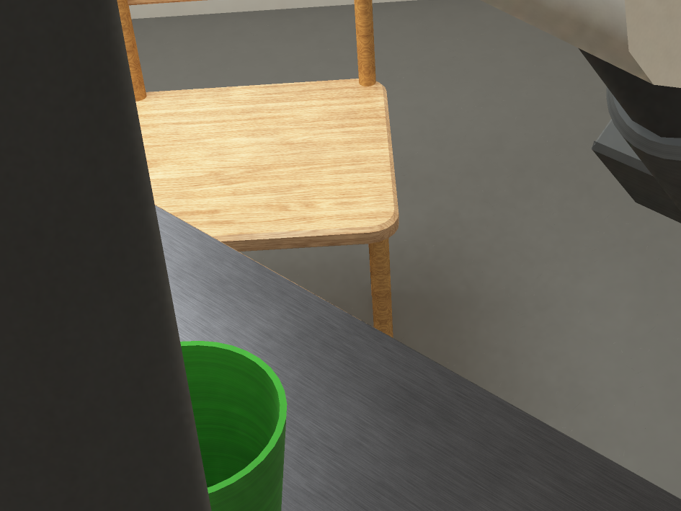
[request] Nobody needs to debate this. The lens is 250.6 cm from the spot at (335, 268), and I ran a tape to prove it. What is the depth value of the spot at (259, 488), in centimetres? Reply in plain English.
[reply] 51.7 cm from the camera.
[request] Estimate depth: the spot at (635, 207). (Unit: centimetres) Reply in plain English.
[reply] The camera is 261.4 cm from the spot at (635, 207).
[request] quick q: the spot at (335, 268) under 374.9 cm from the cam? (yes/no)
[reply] Yes
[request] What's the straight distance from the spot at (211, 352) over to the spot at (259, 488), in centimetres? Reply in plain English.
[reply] I get 8.5 cm.
